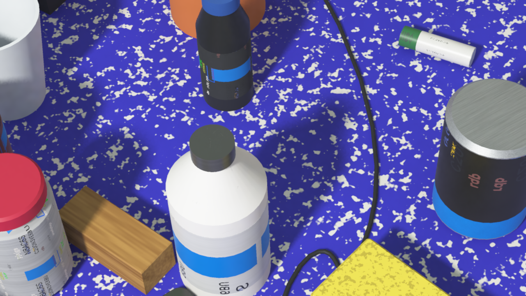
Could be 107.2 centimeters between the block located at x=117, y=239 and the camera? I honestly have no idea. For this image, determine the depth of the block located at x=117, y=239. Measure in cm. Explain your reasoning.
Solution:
Actual size ≈ 4.4 cm
Endpoints: (99, 262), (131, 216)
Apparent size = √((131 − 99)² + (262 − 216)²) = 56 px
Focal length ≈ 1100 px
Depth = focal length × actual size ÷ apparent size = 1100 × 4.4 ÷ 56 = 86.4 cm
